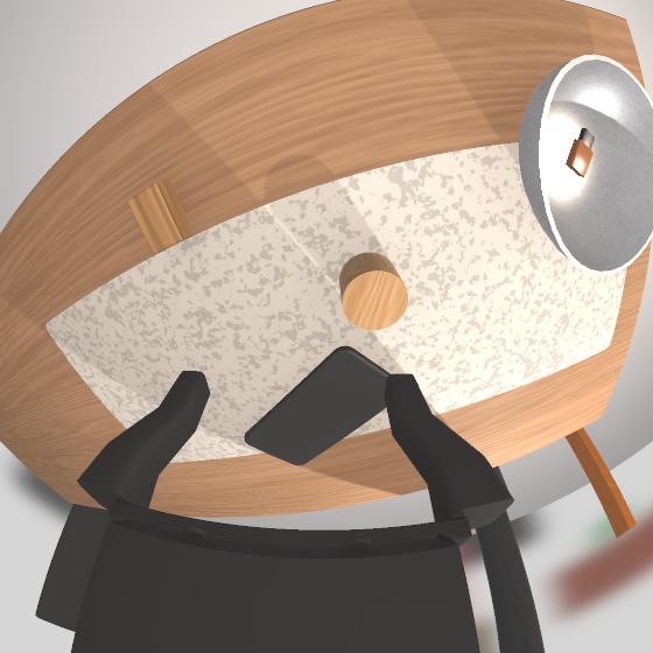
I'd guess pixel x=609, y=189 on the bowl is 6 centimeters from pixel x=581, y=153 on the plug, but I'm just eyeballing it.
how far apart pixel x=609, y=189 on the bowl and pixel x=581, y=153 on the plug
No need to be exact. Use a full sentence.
As the crow flies, pixel x=609, y=189 on the bowl to pixel x=581, y=153 on the plug is 4 centimeters.
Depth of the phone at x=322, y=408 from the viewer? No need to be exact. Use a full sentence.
The scene depth at the phone at x=322, y=408 is 25 centimeters.
